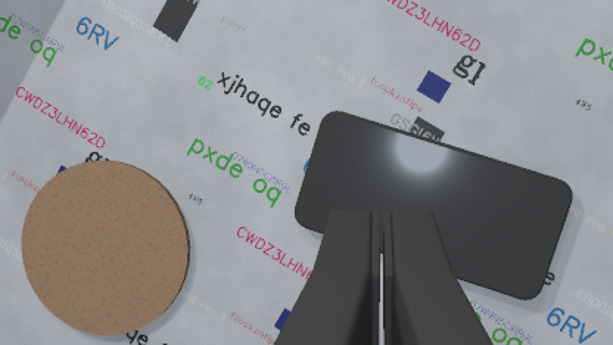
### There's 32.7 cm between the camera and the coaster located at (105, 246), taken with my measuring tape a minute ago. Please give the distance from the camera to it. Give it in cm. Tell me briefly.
32.7 cm, going by the figure you gave.

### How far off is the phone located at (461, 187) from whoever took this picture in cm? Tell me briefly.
That's 28.1 cm.

